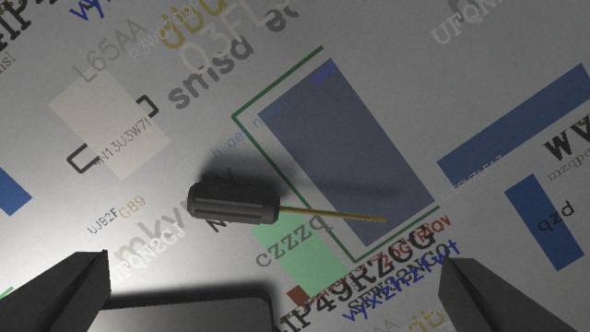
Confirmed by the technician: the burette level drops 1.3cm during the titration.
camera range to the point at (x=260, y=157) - 28.9cm
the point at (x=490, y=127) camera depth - 28.7cm
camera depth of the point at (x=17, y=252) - 30.6cm
